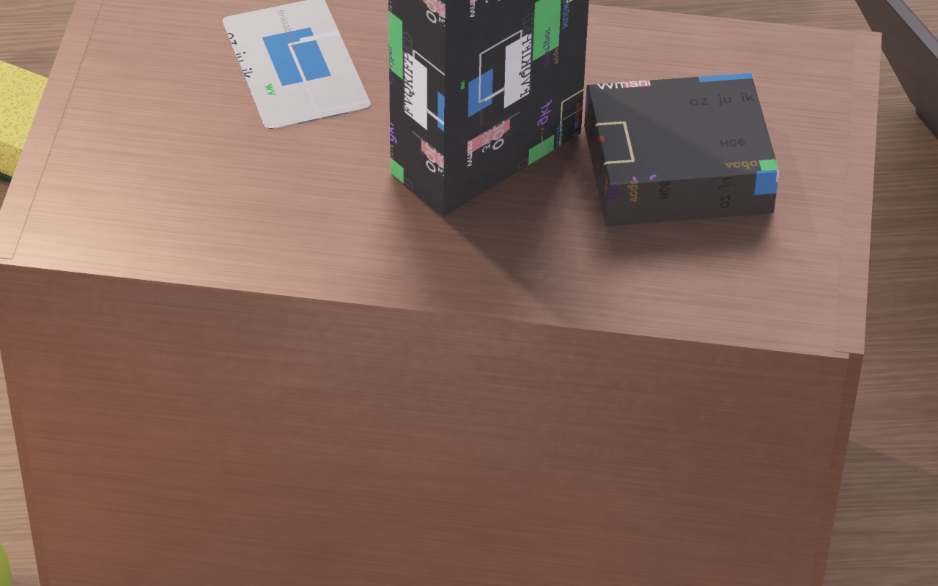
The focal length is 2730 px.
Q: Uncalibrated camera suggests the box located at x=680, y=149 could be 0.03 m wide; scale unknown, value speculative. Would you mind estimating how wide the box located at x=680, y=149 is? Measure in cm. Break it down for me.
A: Distance from the camera ≈ 129.4 cm
Endpoints: (591, 156), (770, 141)
Apparent span = sqrt((770 - 591)^2 + (156 - 141)^2) = 180 px
Real span = distance from the camera * apparent span / focal length = 129.4 * 180 / 2730 = 8.5 cm
